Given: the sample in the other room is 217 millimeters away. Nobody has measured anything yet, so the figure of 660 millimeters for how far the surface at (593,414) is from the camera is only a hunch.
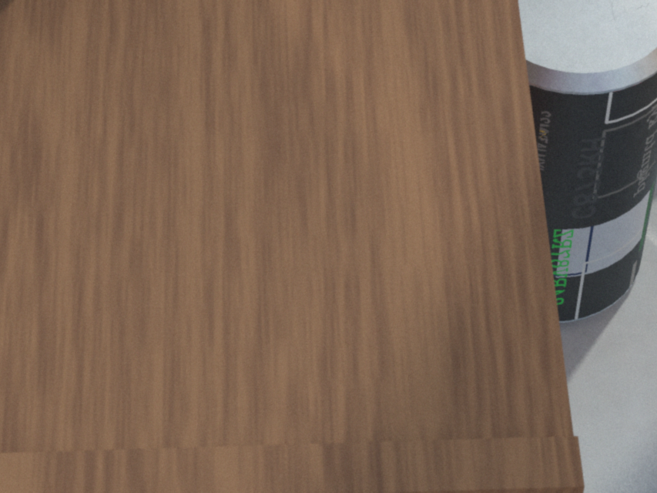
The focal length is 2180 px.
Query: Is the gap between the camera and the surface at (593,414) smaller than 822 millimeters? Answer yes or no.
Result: Yes.
